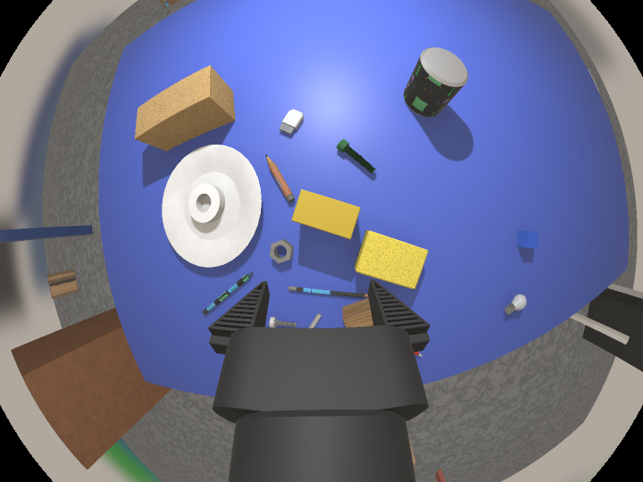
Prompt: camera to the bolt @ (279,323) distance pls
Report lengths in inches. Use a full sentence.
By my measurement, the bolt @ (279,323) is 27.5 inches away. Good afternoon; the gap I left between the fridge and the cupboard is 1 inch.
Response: Along the camera's viewing axis, the bolt @ (279,323) is 27.5 inches out.

